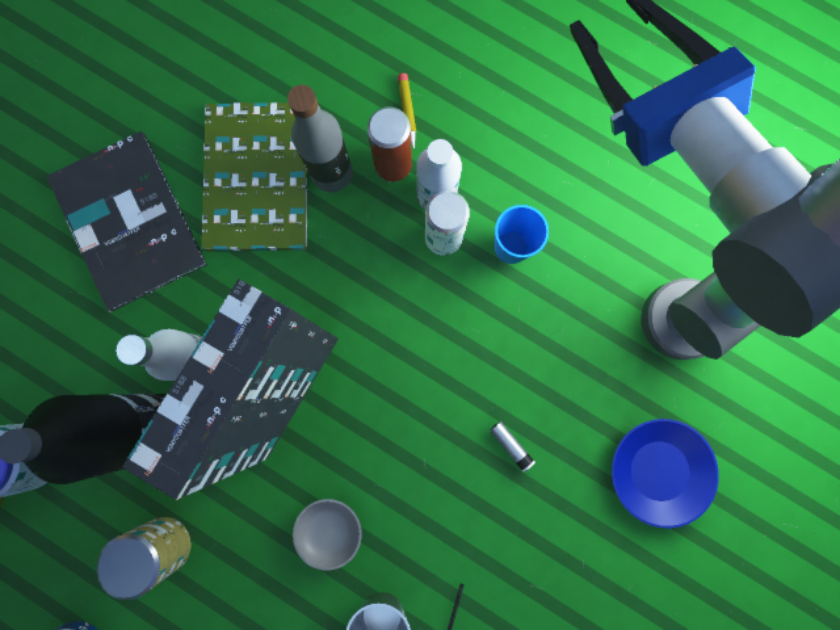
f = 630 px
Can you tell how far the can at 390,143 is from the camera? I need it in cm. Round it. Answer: About 77 cm.
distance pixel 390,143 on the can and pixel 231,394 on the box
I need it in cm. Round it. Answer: About 38 cm.
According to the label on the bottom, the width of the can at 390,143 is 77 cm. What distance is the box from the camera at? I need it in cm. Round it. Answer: About 55 cm.
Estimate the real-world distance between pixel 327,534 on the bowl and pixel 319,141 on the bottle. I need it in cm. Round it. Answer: About 51 cm.
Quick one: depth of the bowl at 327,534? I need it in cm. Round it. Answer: About 84 cm.
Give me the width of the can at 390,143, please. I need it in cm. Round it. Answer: That 77 cm doesn't fit this picture. I'd estimate 5 cm.
